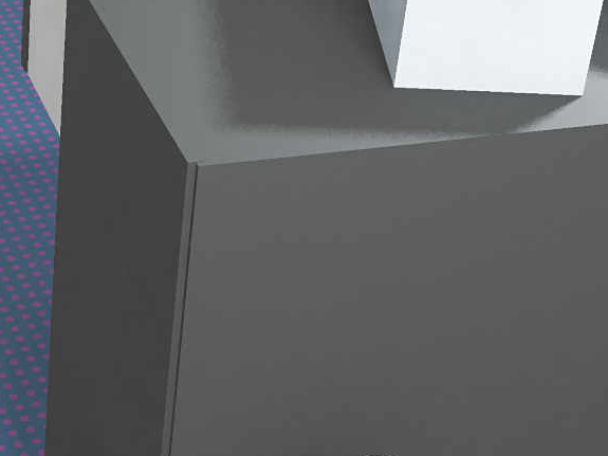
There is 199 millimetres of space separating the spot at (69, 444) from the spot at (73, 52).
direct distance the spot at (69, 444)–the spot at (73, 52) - 199 millimetres
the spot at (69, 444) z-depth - 906 millimetres
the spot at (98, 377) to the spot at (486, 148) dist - 216 millimetres
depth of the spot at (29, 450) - 1048 millimetres
